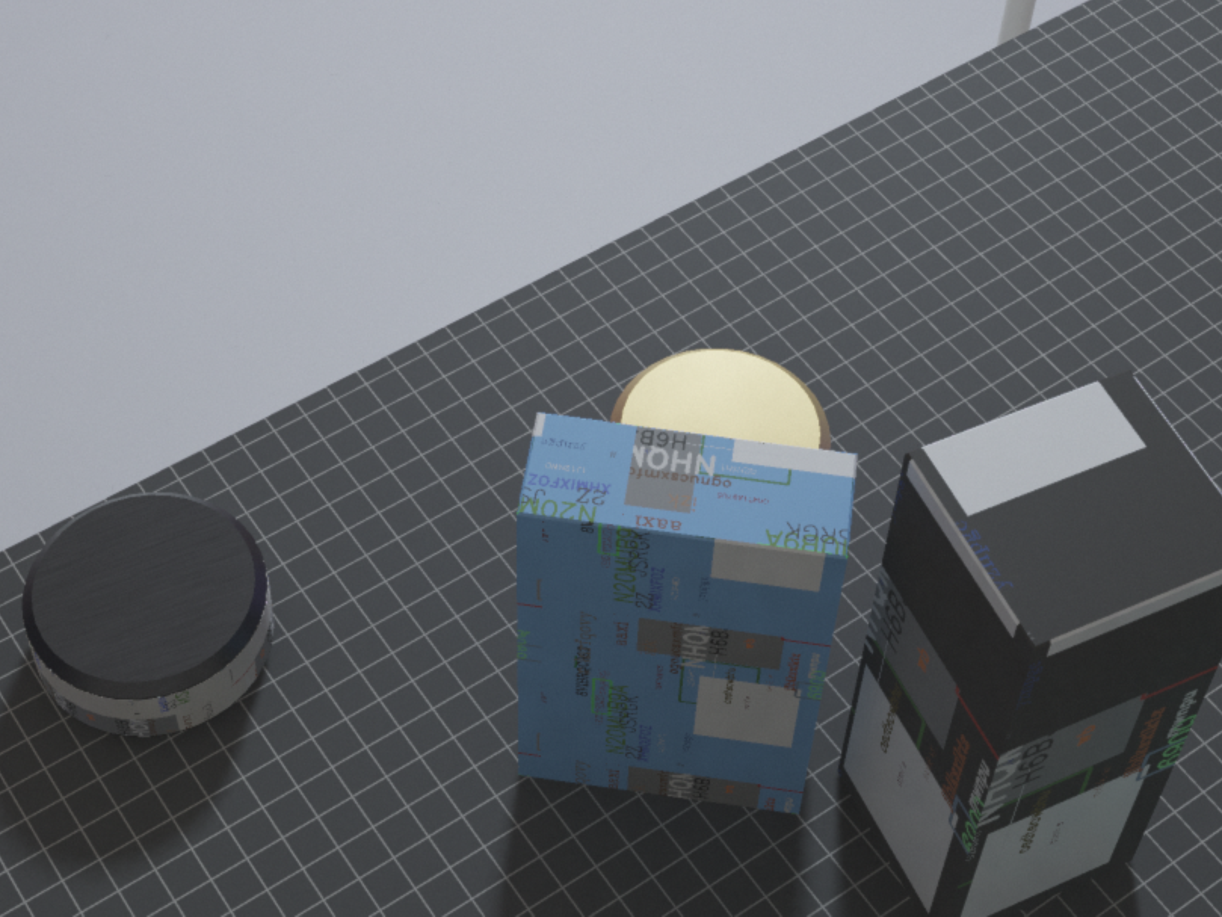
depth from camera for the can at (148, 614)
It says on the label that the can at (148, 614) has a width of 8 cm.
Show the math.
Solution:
Physical size ≈ 8.0 cm (given)
Opposite edges: (30, 648), (268, 580)
Apparent size = sqrt((268 - 30)^2 + (648 - 580)^2) = 248 px
Focal length ≈ 2340 px
Distance = focal length * physical size / apparent size = 2340 * 8.0 / 248 = 75.5 cm
